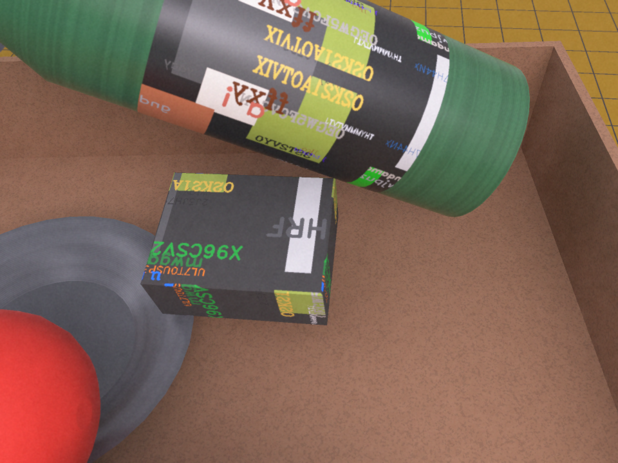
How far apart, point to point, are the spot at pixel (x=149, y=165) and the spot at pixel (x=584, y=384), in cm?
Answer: I'd say 27.7 cm.
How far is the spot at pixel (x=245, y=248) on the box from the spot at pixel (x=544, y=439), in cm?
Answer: Roughly 15.2 cm in a straight line.
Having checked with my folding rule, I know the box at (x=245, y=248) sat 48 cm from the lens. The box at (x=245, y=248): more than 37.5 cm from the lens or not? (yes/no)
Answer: yes
